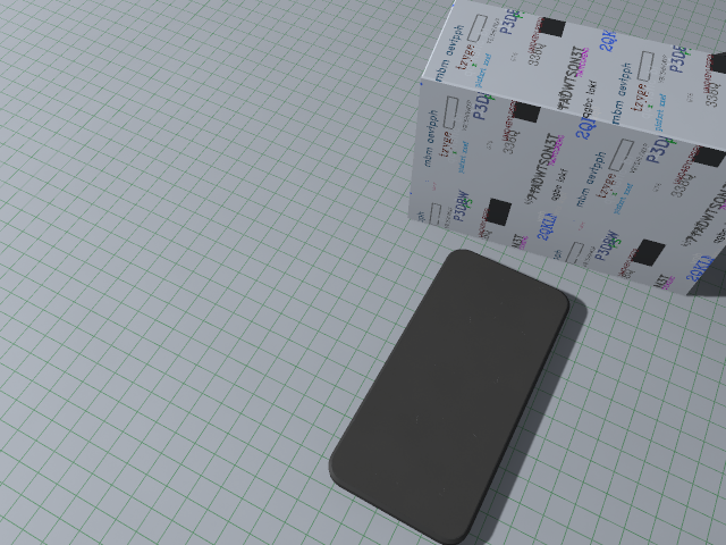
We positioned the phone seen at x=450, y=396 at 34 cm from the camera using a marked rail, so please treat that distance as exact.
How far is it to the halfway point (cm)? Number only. 17
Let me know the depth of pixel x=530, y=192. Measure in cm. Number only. 35.4
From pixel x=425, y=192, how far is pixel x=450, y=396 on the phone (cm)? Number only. 11.5
